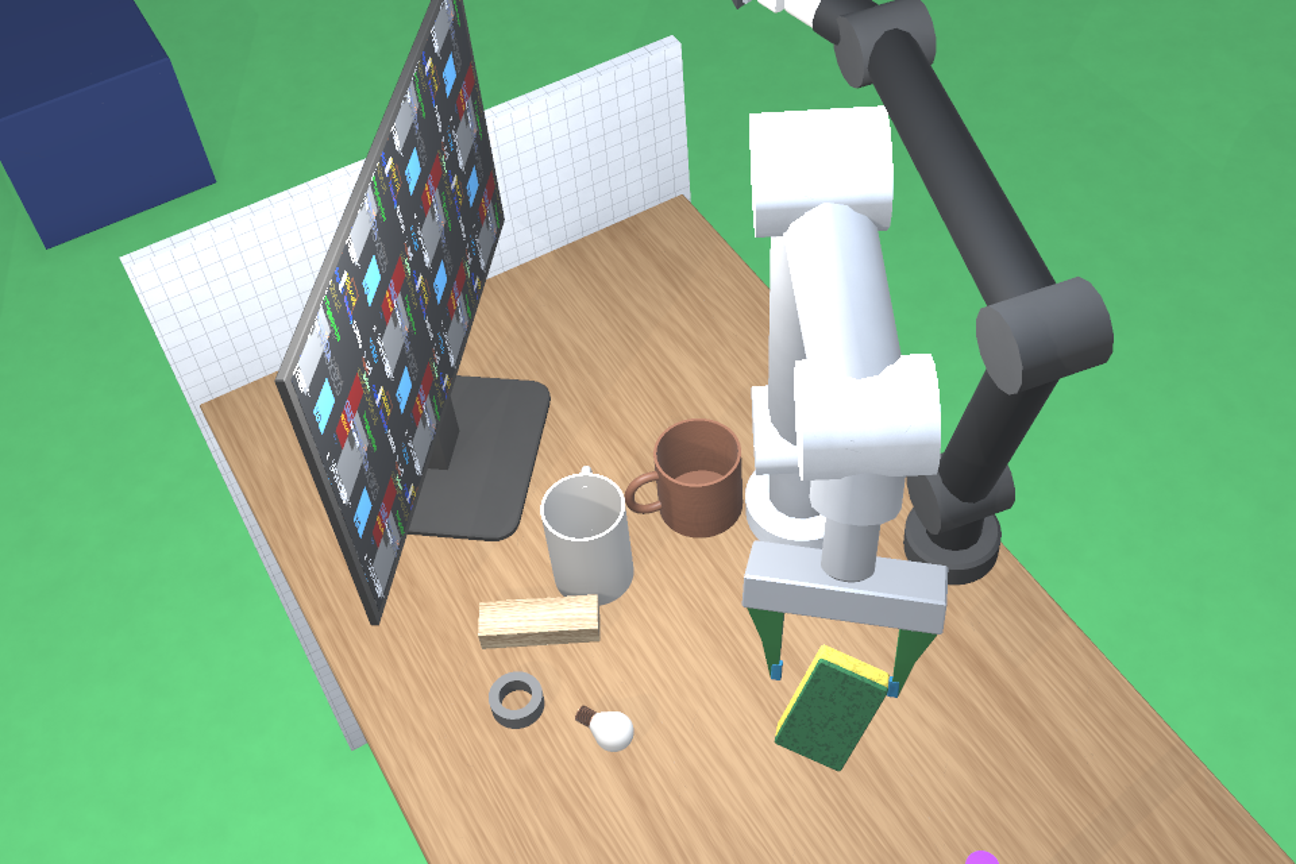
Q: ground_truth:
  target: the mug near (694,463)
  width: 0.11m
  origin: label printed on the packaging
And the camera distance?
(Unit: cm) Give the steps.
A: True size: about 11.0 cm (from the question)
Edges: (654, 456), (741, 498)
Size in pixels = sqrt((741 - 654)^2 + (498 - 456)^2) = 97 px
Focal length: about 1490 px
Depth = focal length * true size / size in pixels = 1490 * 11.0 / 97 = 169.0 cm
